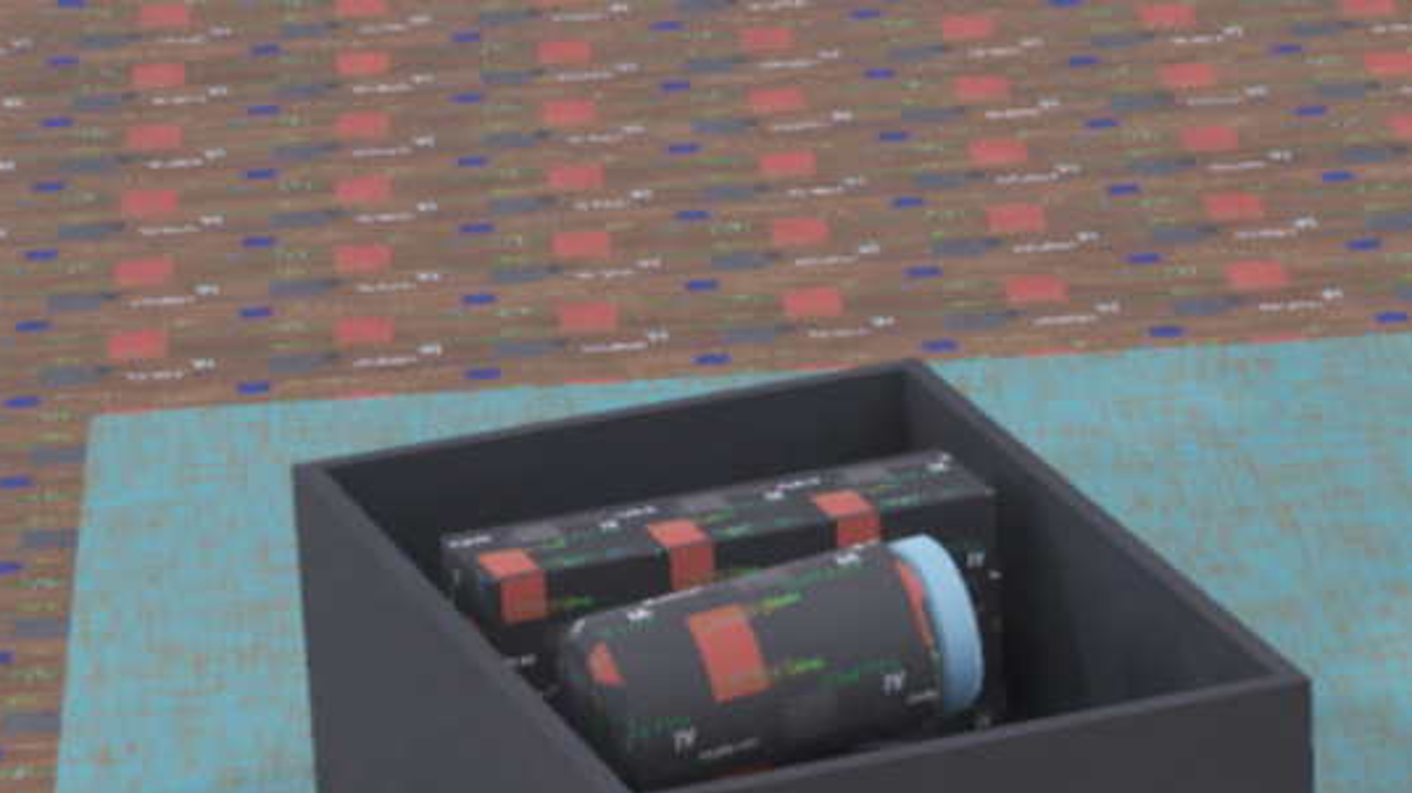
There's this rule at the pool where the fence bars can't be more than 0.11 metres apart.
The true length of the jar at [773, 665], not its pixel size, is 0.15 metres.
